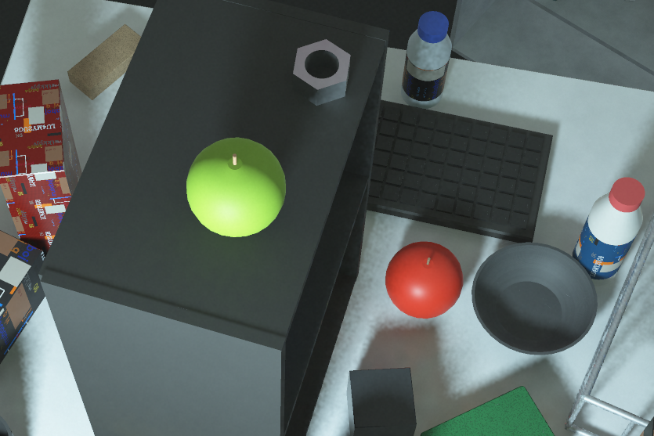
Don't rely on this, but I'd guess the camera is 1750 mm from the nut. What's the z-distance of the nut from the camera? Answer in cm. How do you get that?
Real size ≈ 3.9 cm
Endpoints: (293, 68), (348, 76)
Size in pixels = √((348 - 293)² + (76 - 68)²) = 56 px
Focal length ≈ 1340 px
Depth = focal length × real size / size in pixels = 1340 × 3.9 / 56 = 93.3 cm
